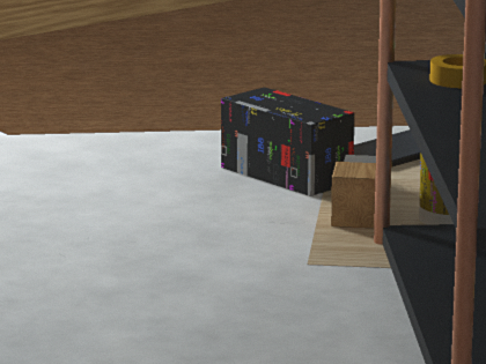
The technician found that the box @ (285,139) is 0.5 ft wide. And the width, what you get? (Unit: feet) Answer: 0.5 ft
